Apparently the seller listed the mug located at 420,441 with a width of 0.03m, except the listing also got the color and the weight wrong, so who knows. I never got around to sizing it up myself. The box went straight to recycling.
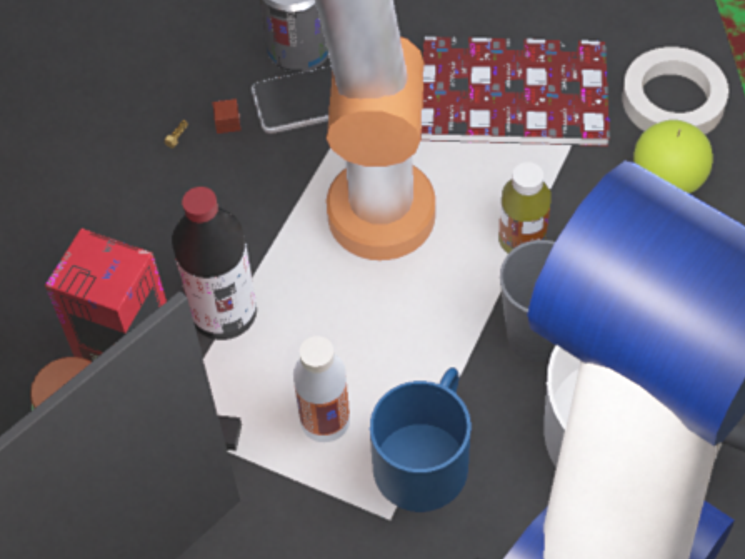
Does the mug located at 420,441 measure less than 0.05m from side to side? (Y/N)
N
